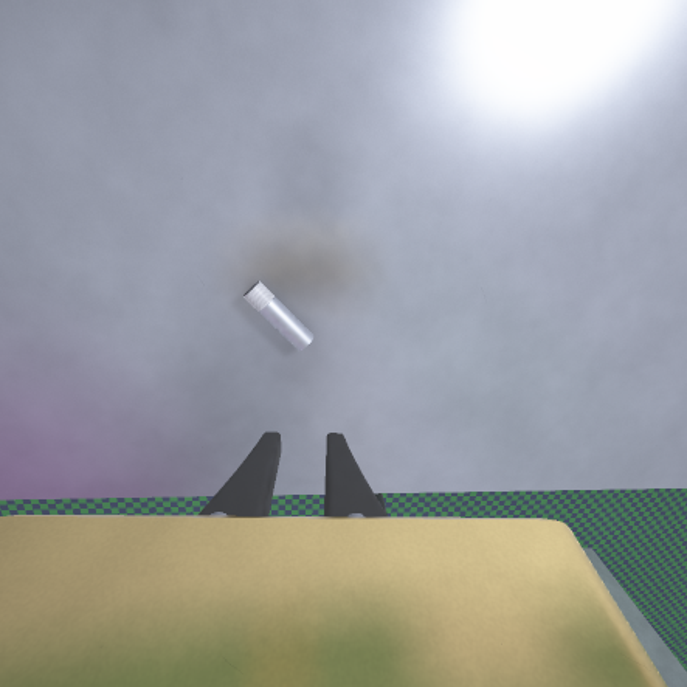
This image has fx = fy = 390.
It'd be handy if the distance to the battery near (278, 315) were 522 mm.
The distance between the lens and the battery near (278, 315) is 244 mm.
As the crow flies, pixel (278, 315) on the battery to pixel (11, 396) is 188 mm.
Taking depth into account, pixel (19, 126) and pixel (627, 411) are 446 mm apart.
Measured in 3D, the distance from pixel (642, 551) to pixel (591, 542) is 252 mm.
